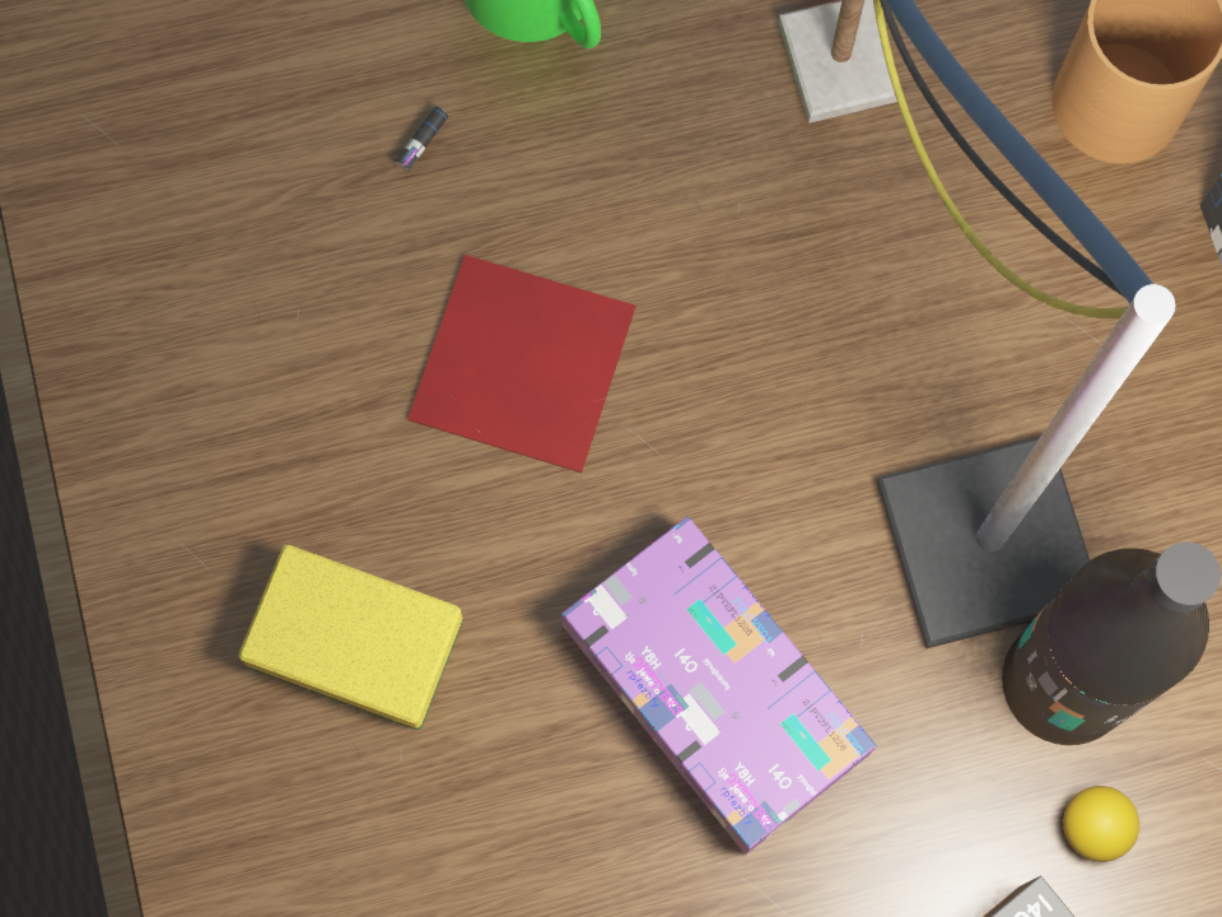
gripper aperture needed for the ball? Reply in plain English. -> That'd be about 0.04 m.
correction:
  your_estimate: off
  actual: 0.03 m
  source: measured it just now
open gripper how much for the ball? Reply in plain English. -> The stated value is 0.03 m.
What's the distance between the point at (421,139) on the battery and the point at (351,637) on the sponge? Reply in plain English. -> It comes to 0.23 m.
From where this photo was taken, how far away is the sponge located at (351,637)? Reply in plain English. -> Depth: 1 m.
